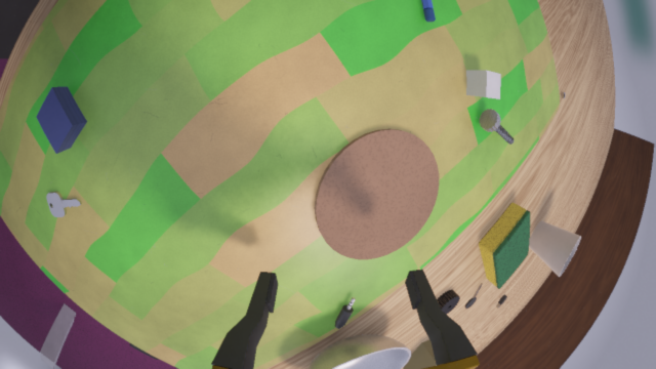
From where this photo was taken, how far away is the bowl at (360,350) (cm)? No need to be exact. 17 cm
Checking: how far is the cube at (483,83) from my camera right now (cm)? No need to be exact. 14 cm
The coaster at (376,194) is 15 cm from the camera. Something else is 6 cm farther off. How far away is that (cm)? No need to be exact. 21 cm
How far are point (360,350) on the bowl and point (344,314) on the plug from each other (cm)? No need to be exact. 4 cm
